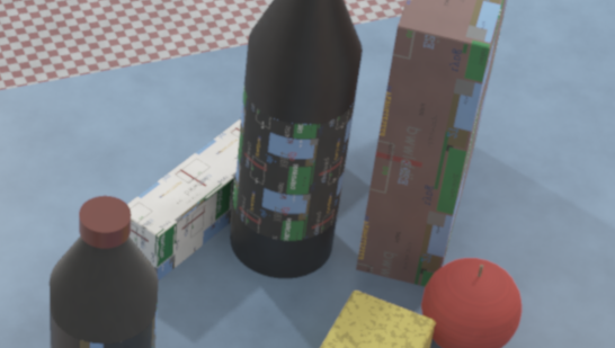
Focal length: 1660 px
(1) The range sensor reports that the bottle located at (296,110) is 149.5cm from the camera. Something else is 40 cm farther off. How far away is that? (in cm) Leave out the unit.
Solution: 189.5
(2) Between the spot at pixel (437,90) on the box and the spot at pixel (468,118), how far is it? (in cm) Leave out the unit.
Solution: 4
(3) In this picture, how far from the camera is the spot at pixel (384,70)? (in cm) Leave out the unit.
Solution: 189.8
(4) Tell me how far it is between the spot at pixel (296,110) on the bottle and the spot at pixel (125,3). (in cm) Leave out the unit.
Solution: 196
